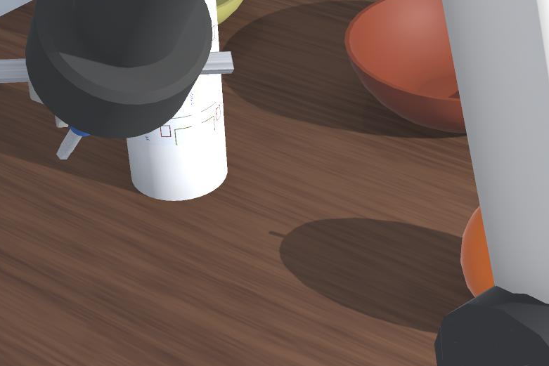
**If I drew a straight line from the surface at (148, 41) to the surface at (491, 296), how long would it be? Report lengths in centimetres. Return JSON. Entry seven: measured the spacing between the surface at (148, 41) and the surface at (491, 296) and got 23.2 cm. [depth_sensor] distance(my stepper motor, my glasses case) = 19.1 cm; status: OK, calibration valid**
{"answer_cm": 23.2}

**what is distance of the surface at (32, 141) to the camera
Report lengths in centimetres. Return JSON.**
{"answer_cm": 88.3}

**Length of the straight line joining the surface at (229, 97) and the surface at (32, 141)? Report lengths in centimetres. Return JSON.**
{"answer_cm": 15.4}

